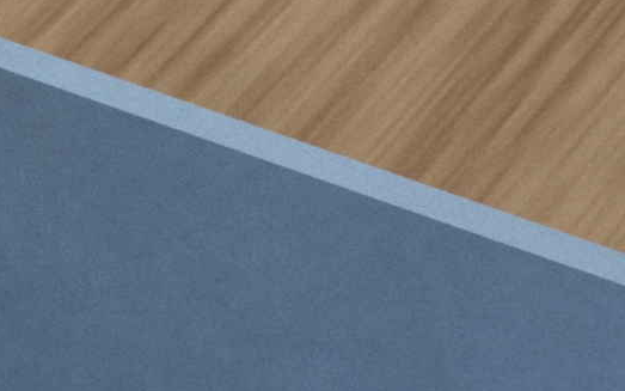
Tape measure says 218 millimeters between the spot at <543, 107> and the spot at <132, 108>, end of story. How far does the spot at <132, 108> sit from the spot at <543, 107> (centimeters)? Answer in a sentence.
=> The vector from the spot at <543, 107> to the spot at <132, 108> has a length of 21.8 cm.
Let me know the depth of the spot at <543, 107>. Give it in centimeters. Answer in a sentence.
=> The camera sees the spot at <543, 107> at a depth of 72.6 cm.
